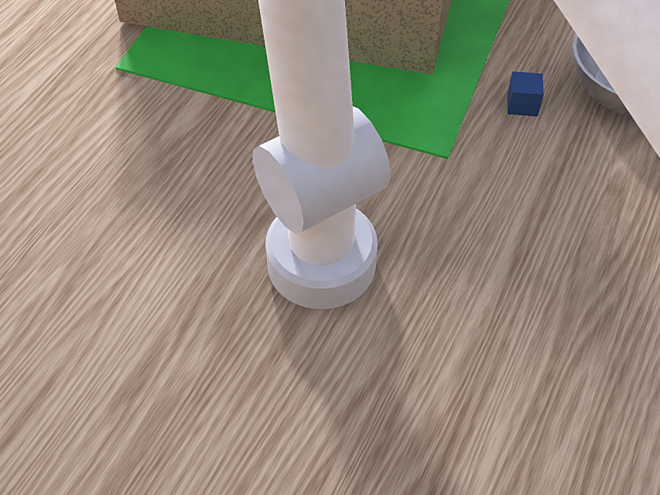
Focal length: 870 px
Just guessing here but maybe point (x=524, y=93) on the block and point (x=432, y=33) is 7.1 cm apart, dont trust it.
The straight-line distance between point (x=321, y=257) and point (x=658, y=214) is 28.2 cm.
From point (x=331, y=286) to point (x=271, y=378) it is 7.6 cm.
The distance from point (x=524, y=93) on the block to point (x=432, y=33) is 9.4 cm.
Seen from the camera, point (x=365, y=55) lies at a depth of 78.7 cm.
